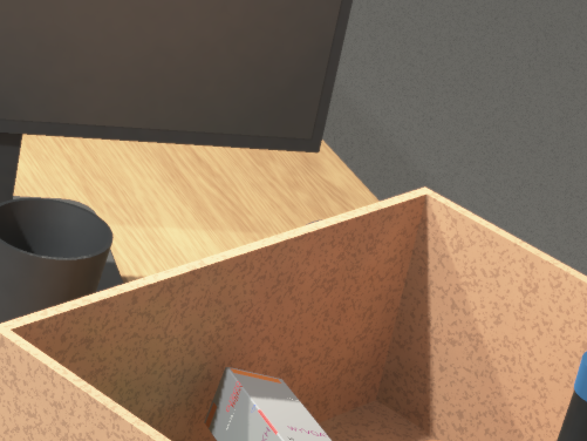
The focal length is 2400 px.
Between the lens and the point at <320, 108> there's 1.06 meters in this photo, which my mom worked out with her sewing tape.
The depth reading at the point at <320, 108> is 1.06 meters.
